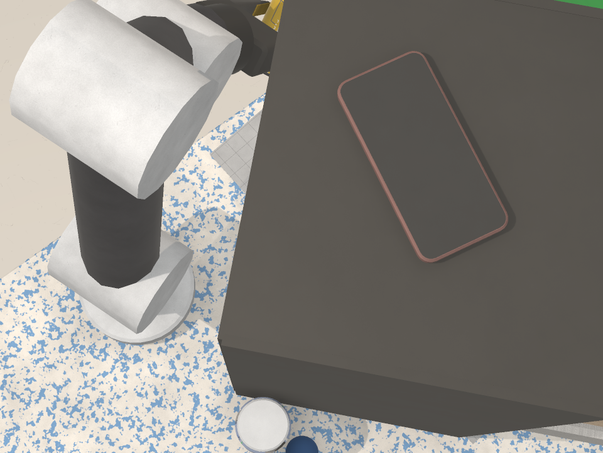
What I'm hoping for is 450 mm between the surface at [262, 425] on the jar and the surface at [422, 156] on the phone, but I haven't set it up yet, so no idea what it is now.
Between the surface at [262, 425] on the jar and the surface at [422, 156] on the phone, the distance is 519 mm.
